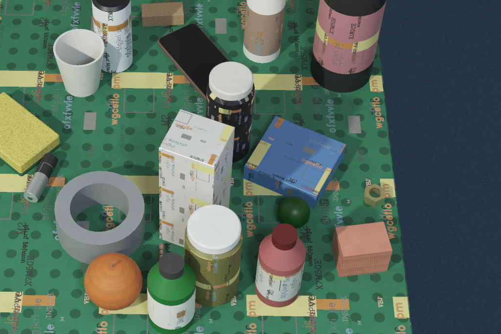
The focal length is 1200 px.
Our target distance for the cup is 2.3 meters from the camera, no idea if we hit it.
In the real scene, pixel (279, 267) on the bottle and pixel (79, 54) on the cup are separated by 0.47 meters, point to point.
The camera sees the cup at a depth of 1.71 meters.
